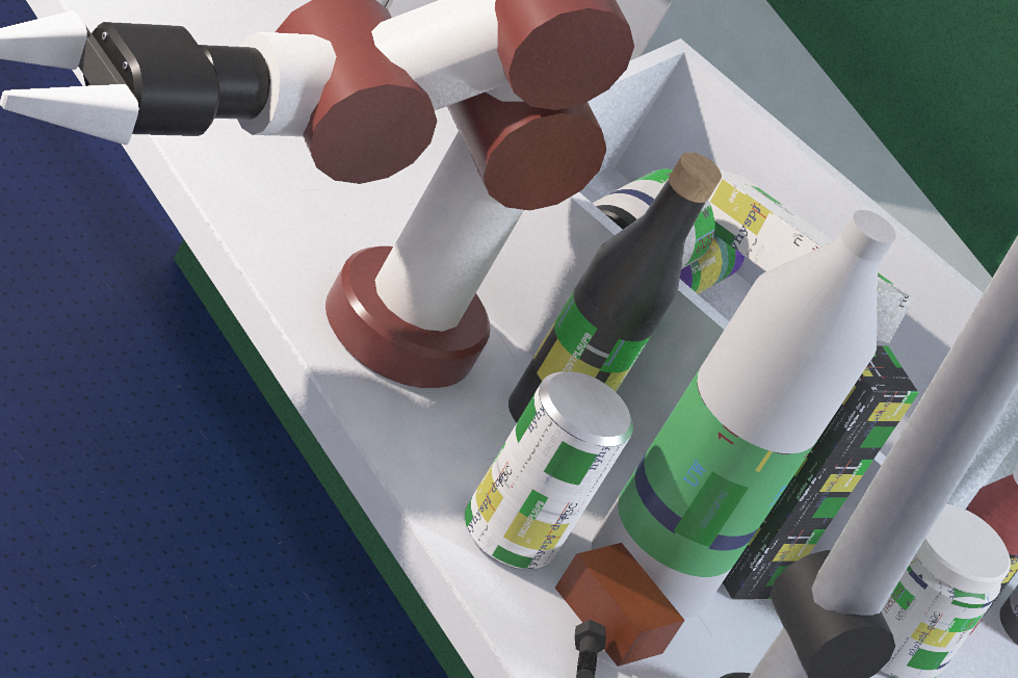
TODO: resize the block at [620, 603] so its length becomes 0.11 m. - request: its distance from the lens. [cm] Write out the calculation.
Actual size ≈ 8.2 cm
Endpoints: (579, 553), (659, 653)
Apparent size = √((659 − 579)² + (653 − 553)²) = 128 px
Focal length ≈ 3680 px
Distance = focal length × actual size ÷ apparent size = 3680 × 8.2 ÷ 128 = 235.7 cm
